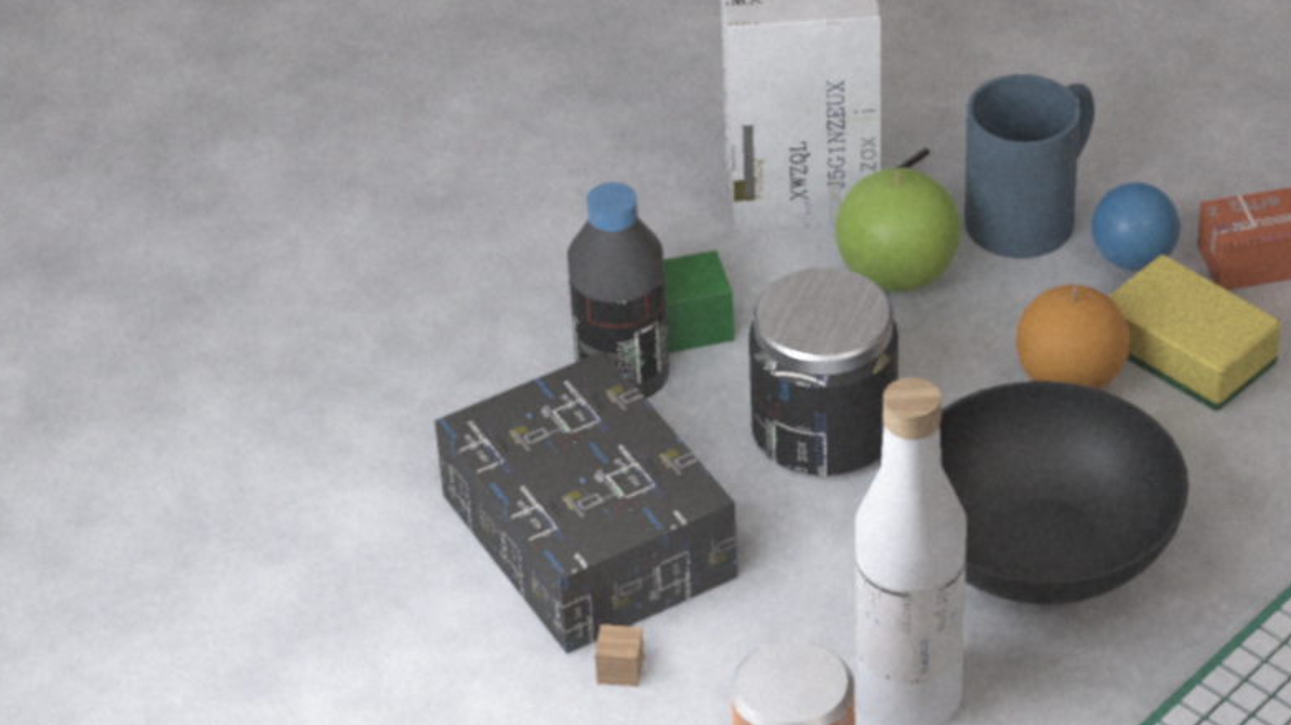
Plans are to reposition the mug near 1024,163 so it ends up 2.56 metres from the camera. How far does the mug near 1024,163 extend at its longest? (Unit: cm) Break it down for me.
Distance: about 237.5 cm
Opposite edges: (1026, 258), (1031, 75)
Apparent size = sqrt((1031 - 1026)^2 + (258 - 75)^2) = 183 px
Focal length: about 3710 px
Real size = distance * apparent size / focal length = 237.5 * 183 / 3710 = 11.7 cm
